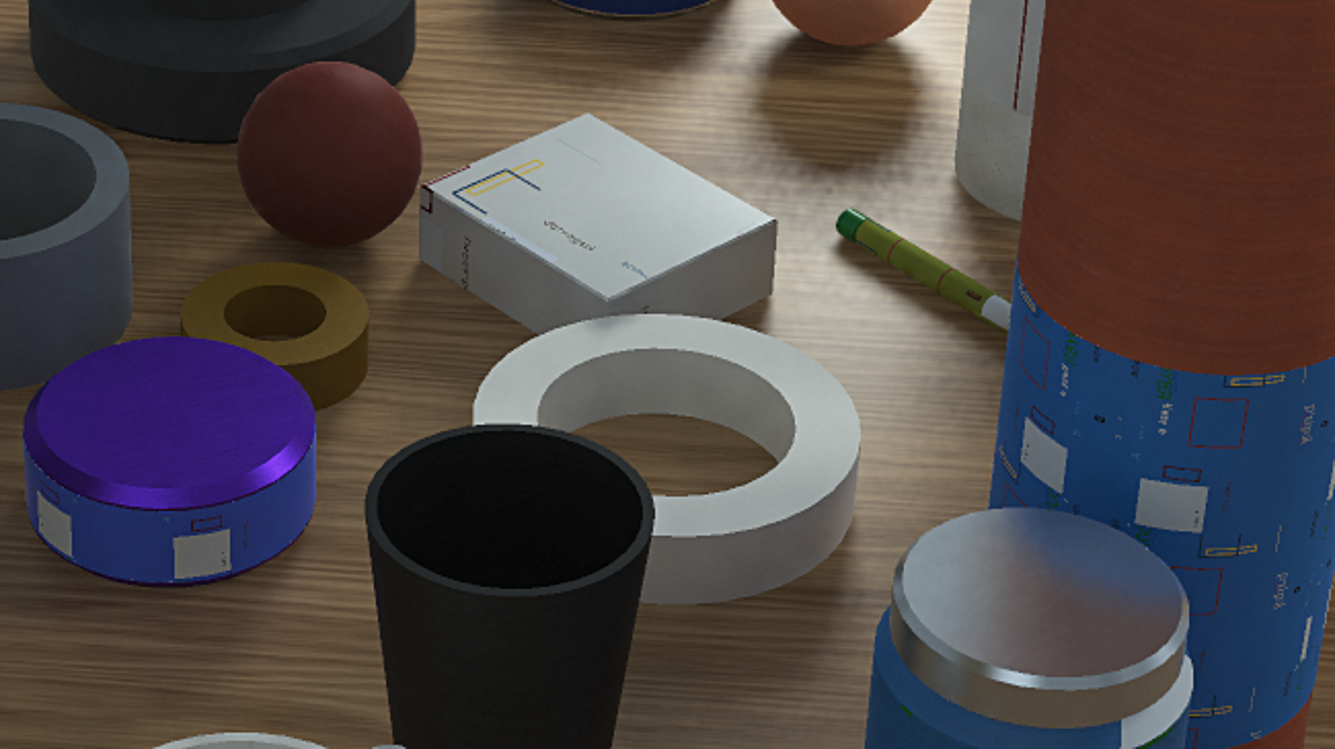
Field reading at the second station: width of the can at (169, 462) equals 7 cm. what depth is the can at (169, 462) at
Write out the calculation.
True size = 7.0 cm, as given
Endpoints: (25, 462), (315, 462)
Apparent size = 315 − 25 = 290 px
Focal length ≈ 3660 px
Depth = focal length × true size / apparent size = 3660 × 7.0 / 290 = 88.3 cm
